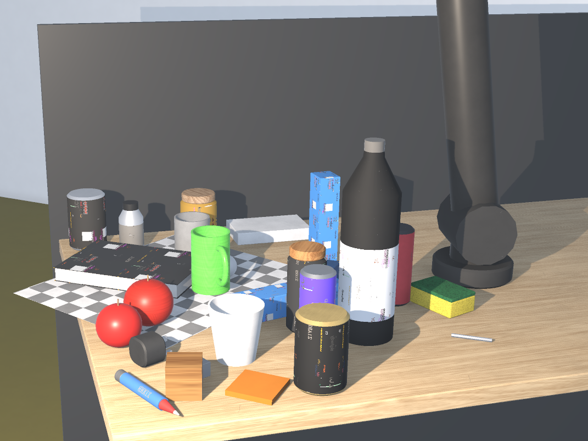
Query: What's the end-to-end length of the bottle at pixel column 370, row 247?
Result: approx. 0.32 meters
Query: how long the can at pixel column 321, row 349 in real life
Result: approx. 0.13 meters
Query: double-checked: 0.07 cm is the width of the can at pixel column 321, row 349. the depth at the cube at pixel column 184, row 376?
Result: approx. 1.23 meters
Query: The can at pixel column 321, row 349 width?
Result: About 0.07 meters, going by the photo. Is 0.07 cm a typo?
